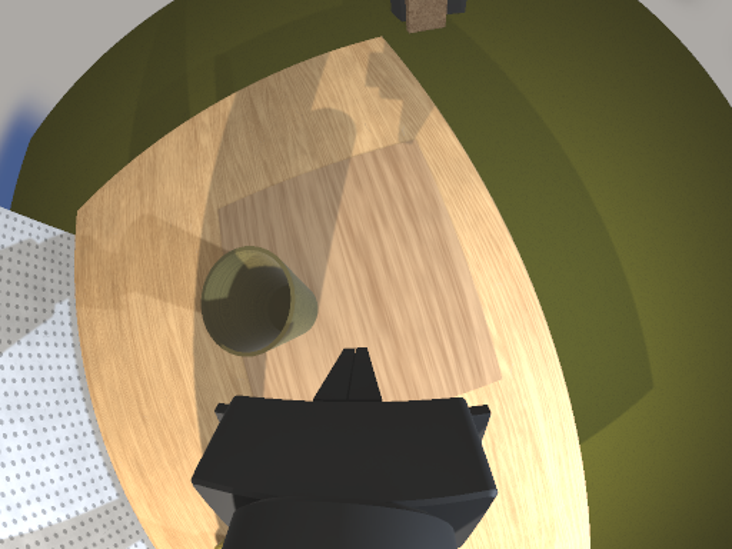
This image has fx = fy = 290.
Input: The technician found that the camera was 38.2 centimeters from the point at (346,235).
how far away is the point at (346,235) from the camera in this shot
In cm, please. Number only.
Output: 38.2
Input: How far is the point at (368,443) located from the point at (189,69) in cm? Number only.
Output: 325.1
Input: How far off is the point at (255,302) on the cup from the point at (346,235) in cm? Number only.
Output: 14.6
